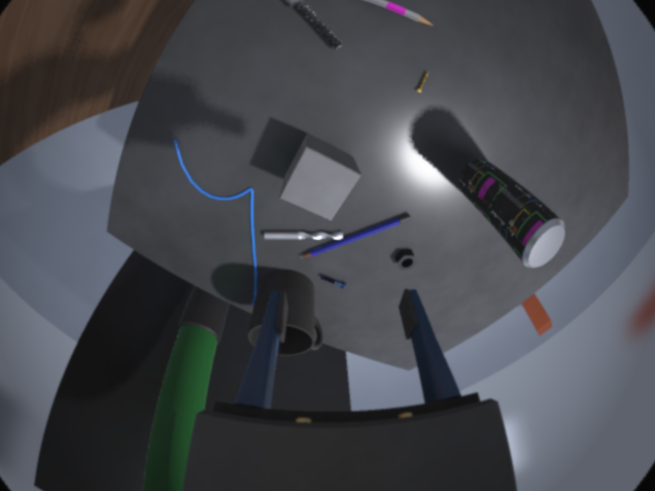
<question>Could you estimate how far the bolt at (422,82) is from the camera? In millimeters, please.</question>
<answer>187</answer>
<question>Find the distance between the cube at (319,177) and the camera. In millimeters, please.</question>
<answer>198</answer>
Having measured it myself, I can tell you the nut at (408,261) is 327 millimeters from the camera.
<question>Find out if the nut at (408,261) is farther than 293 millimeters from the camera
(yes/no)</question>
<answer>Yes.</answer>
